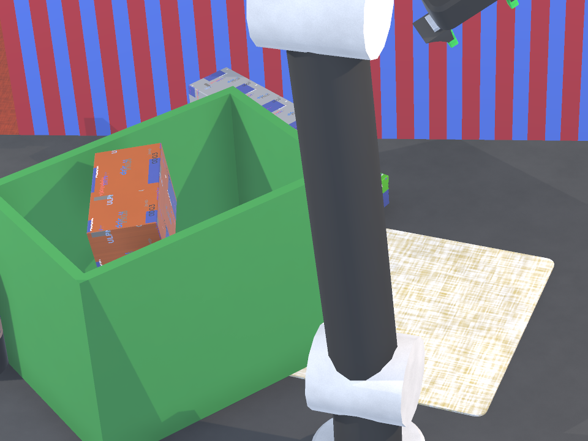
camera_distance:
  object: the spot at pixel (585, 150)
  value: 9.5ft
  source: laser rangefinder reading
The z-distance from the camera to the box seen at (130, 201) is 7.5ft.
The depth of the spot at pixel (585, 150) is 9.5ft.
